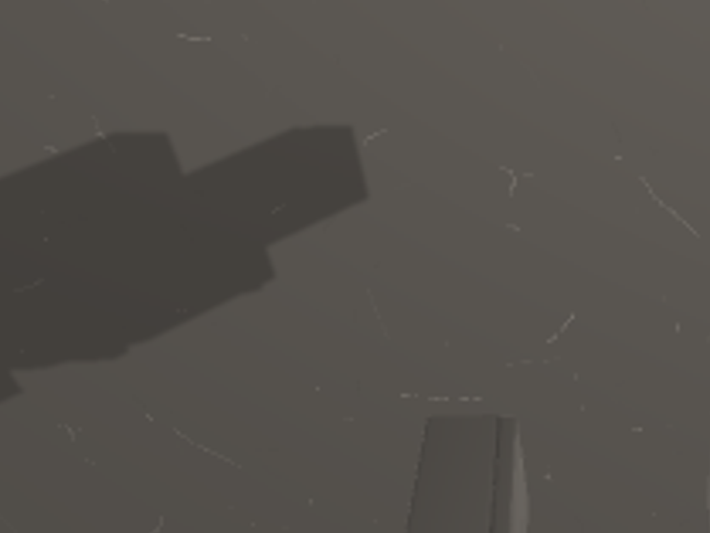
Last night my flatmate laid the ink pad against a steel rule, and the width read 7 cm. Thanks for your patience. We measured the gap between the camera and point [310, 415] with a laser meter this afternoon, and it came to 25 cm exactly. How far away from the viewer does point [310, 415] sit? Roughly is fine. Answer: 25 cm.
